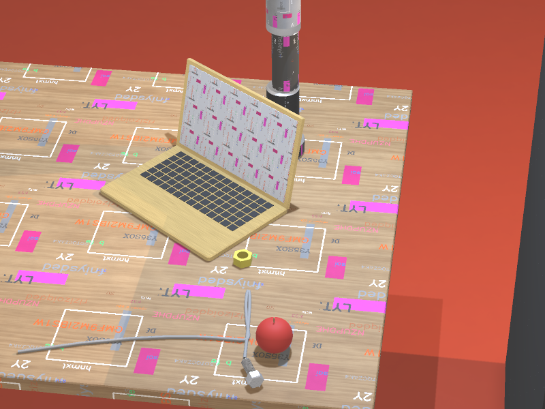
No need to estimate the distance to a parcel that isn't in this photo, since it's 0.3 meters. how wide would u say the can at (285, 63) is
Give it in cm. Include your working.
Depth ≈ 279.8 cm
Opposite edges: (272, 62), (298, 62)
Span in the image = 298 - 272 = 26 px
Focal length ≈ 1450 px
Physical span = depth · span in the image / focal length = 279.8 · 26 / 1450 = 5.0 cm
